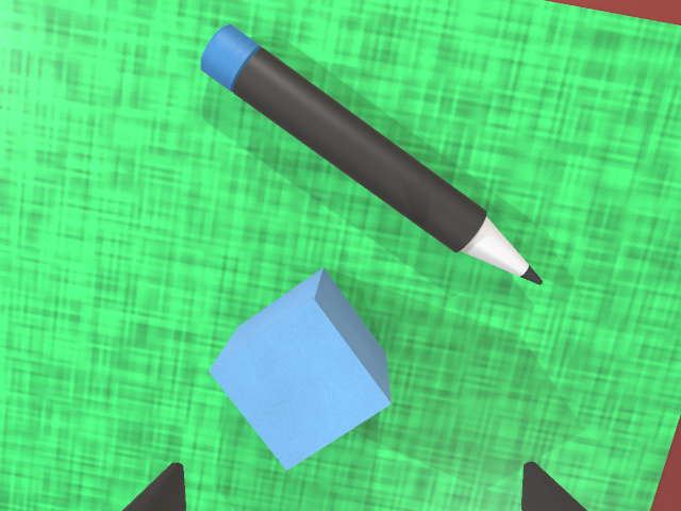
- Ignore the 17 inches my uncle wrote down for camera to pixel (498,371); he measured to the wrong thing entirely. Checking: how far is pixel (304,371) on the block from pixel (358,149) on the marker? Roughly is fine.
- 3 inches or so.
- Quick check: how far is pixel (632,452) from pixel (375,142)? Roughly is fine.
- It's about 6 inches.
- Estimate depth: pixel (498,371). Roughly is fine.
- Around 8 inches.
